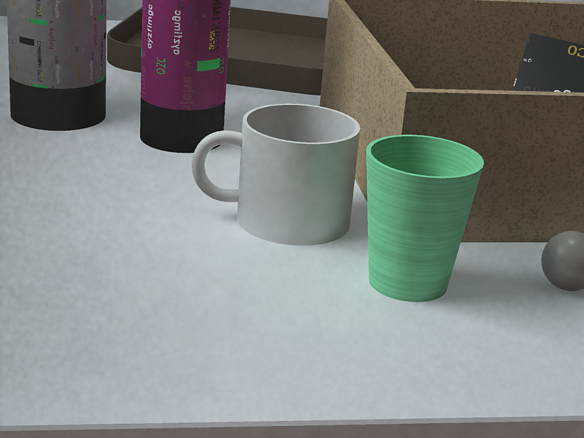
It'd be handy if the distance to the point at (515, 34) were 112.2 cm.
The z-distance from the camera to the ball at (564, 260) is 76.9 cm.
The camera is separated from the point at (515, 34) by 110.1 cm.
